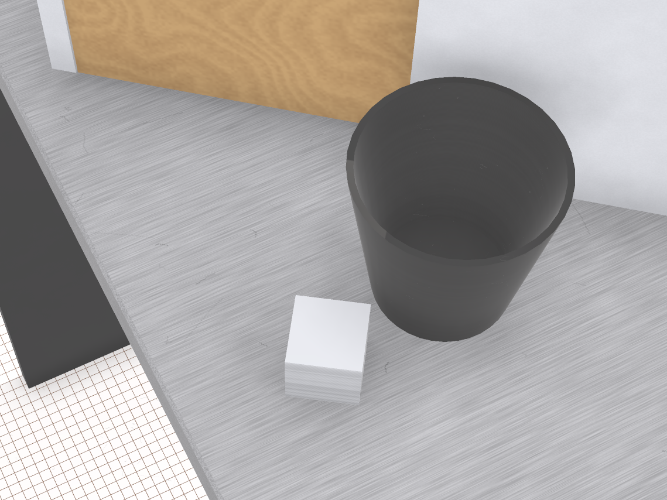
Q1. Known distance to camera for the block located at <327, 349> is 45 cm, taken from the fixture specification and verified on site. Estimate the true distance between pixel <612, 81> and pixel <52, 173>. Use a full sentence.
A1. The 3D distance between pixel <612, 81> and pixel <52, 173> comes to 19 cm.

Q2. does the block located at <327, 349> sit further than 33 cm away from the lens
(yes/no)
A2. Yes

